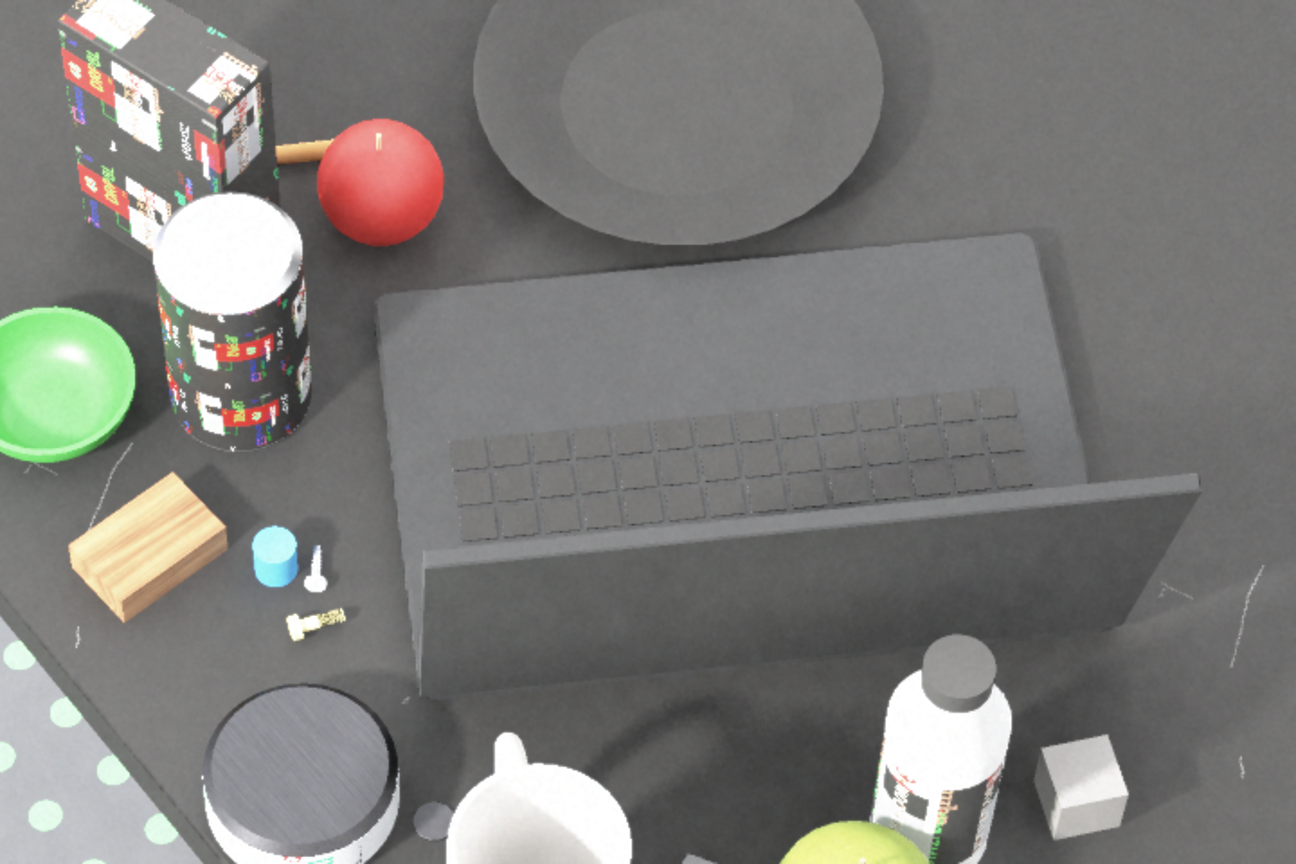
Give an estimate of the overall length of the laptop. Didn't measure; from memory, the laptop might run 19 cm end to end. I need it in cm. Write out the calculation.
Distance from the camera ≈ 194.4 cm
Endpoints: (397, 498), (1078, 428)
Apparent size = √((1078 - 397)² + (498 - 428)²) = 685 px
Focal length ≈ 4220 px
Physical size = distance from the camera × apparent size / focal length = 194.4 × 685 / 4220 = 31.6 cm
